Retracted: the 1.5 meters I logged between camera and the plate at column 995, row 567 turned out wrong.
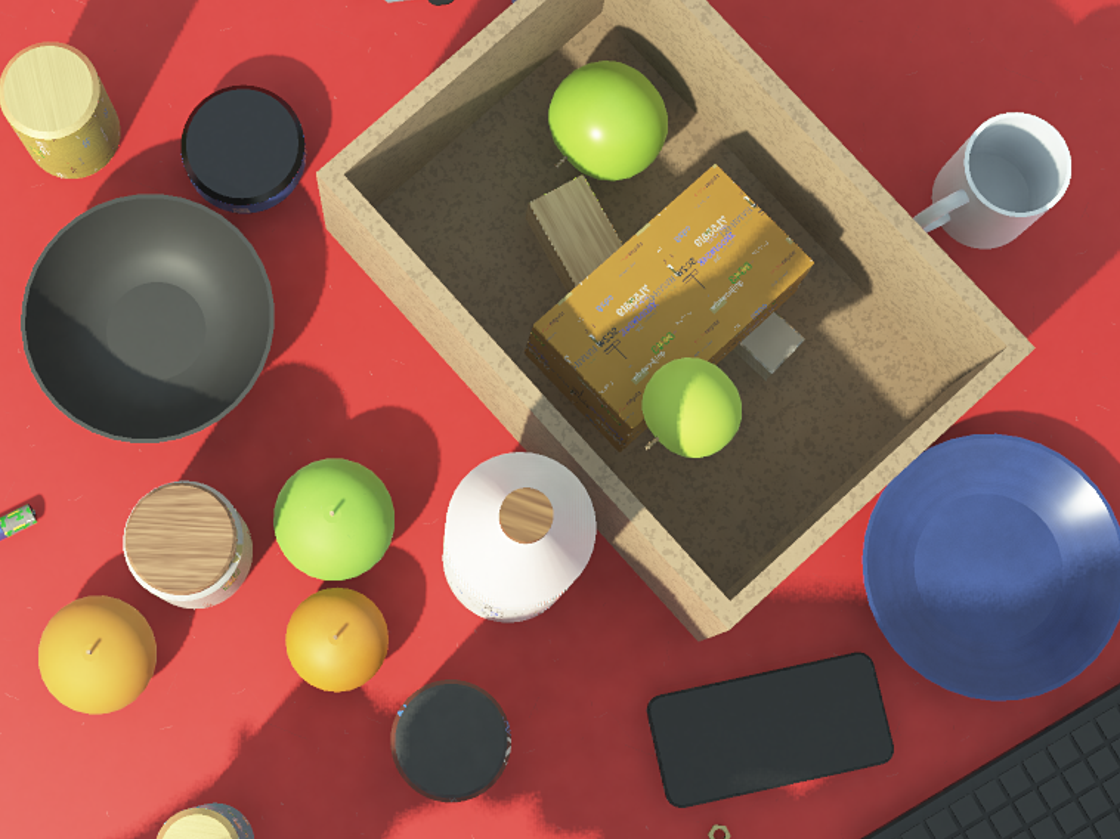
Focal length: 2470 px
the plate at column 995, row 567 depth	1.67 meters
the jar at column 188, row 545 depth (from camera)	1.55 meters
